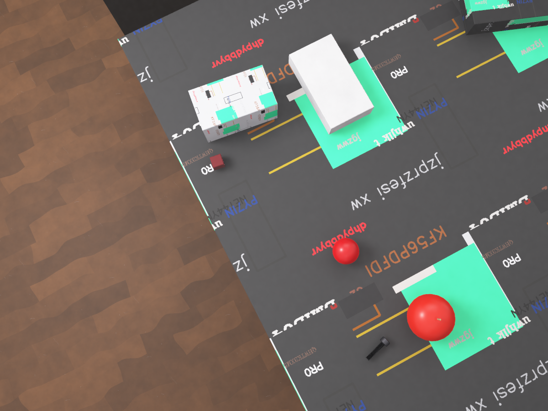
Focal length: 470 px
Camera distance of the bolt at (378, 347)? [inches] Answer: 29.7 inches
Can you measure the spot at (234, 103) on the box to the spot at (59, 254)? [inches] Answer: 36.6 inches
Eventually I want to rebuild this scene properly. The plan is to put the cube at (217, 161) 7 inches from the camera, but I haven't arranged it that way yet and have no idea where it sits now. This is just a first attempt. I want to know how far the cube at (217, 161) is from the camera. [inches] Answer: 31.2 inches
